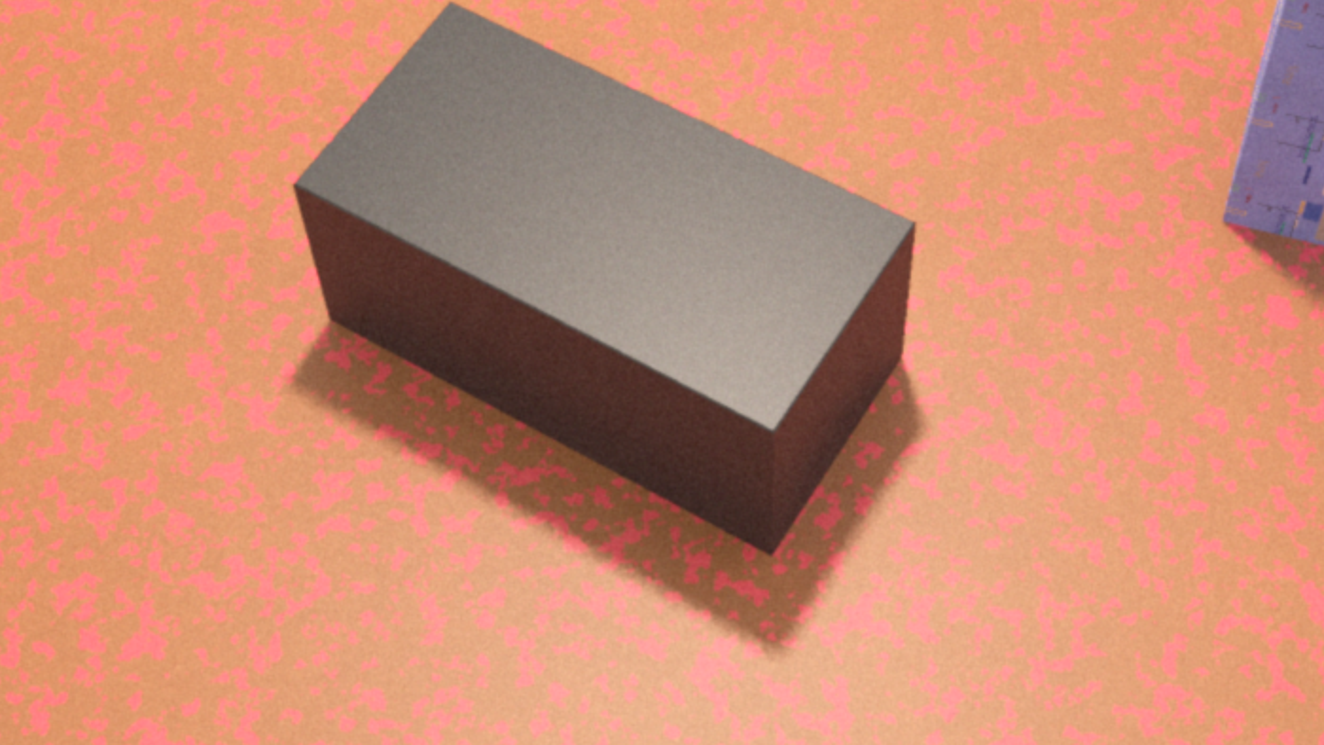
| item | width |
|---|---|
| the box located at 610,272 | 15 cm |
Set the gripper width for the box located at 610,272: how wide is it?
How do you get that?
Physical size: about 15.0 cm (given)
There's nothing to calculate: the width is 15.0 cm.
